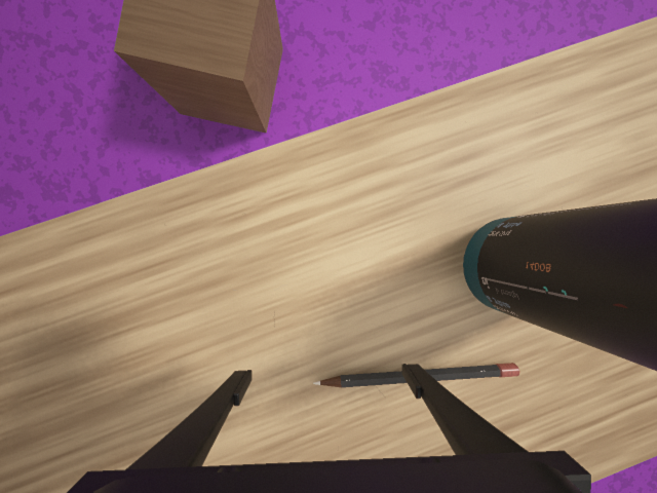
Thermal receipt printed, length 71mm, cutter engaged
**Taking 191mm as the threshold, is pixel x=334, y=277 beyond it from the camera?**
nope

